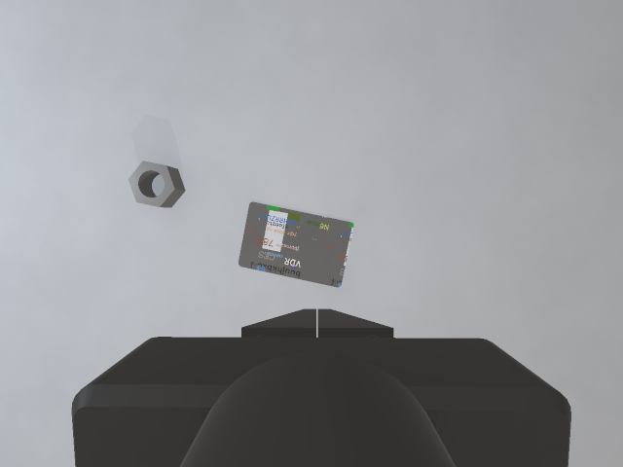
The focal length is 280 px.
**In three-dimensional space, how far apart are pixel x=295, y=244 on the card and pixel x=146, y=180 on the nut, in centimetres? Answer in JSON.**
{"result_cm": 12.8}

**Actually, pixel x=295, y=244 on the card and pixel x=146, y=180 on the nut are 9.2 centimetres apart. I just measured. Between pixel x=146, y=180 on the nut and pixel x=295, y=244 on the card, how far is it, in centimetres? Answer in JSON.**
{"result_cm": 9.2}

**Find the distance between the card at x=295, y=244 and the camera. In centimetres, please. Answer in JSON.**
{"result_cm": 16.5}

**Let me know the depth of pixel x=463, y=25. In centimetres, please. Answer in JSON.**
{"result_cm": 15.3}

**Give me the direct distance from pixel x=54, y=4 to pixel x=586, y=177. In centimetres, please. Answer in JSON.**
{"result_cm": 31.3}

